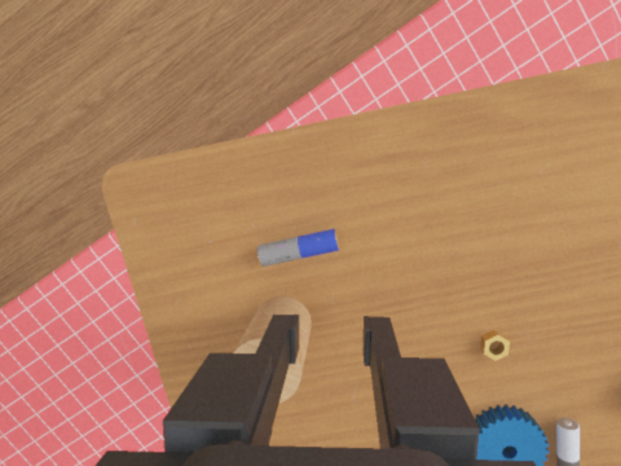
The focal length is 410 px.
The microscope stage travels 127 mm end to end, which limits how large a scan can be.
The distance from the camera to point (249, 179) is 267 mm.
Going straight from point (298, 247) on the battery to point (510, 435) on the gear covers 192 mm.
